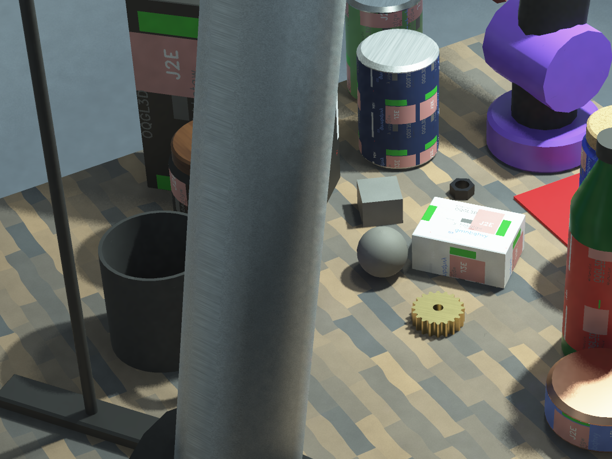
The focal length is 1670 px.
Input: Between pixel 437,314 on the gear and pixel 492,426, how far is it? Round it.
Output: 12 centimeters
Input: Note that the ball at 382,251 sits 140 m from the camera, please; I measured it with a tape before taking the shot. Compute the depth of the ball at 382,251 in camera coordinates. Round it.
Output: 140 m can't be right. It looks like about 137 centimeters.
